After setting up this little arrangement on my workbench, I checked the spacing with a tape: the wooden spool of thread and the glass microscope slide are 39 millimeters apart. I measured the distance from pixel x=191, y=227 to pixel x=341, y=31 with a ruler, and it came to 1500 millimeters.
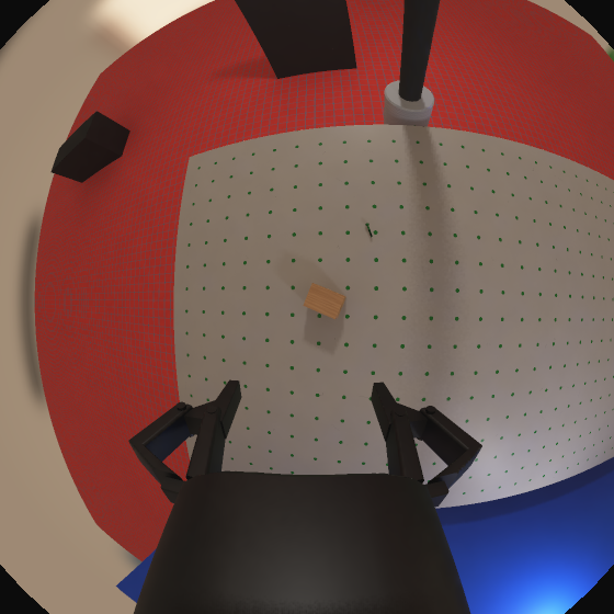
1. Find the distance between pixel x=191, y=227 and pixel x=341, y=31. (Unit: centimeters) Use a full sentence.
Measured in 3D, the distance from pixel x=191, y=227 to pixel x=341, y=31 is 150 centimetres.
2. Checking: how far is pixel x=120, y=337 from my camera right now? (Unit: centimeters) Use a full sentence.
Pixel x=120, y=337 is at a depth of 153.4 centimetres.
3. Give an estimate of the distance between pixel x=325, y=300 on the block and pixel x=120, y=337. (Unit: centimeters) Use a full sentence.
The straight-line distance between pixel x=325, y=300 on the block and pixel x=120, y=337 is 190.7 centimetres.
